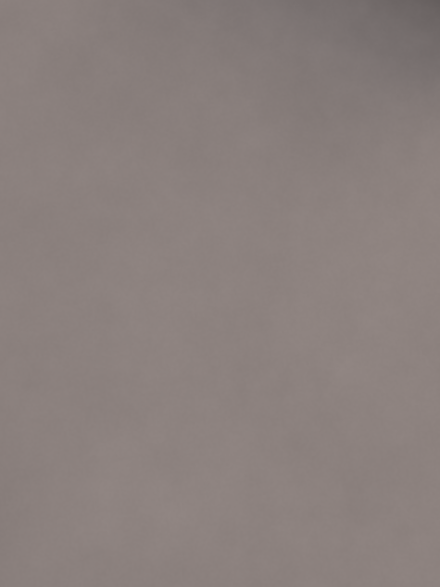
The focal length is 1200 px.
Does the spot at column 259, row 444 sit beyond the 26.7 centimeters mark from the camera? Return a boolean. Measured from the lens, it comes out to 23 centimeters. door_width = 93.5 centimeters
false
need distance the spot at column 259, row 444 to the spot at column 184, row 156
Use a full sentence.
The spot at column 259, row 444 and the spot at column 184, row 156 are 5.8 centimeters apart.
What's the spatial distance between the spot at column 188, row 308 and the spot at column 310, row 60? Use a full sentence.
The segment joining the spot at column 188, row 308 and the spot at column 310, row 60 has a length of 5.6 centimeters.
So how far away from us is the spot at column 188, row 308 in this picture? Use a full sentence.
The range from the camera to the spot at column 188, row 308 is 23.4 centimeters.
